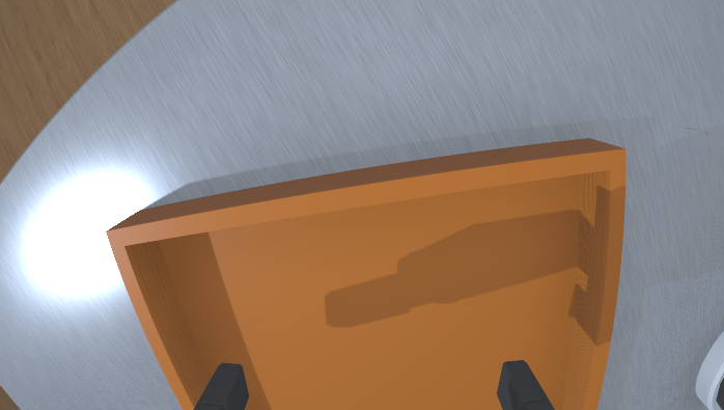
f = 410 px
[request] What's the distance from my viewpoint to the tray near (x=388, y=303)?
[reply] 18.5 cm
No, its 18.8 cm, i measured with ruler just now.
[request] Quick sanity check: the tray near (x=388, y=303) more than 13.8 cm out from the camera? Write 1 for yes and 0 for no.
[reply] 1
